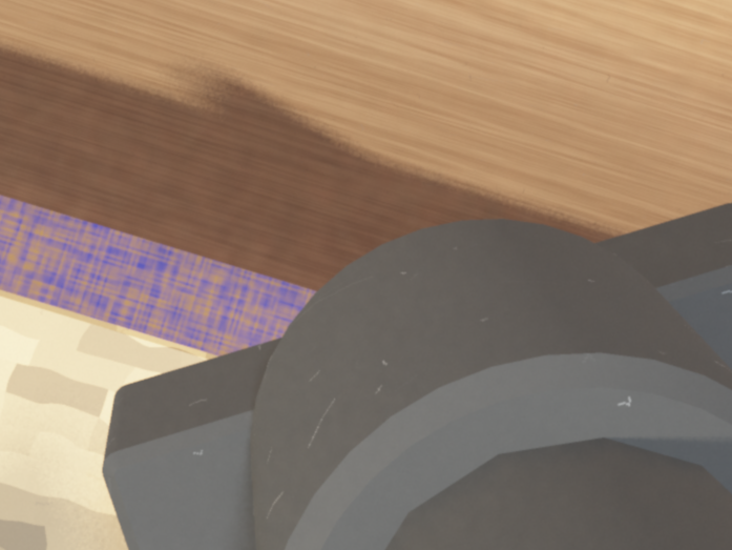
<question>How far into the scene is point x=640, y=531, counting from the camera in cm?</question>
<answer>16.5 cm.</answer>
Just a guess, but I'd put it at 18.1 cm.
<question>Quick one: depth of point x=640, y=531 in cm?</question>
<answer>16.5 cm.</answer>
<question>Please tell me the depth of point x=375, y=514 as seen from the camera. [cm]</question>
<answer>18.9 cm.</answer>
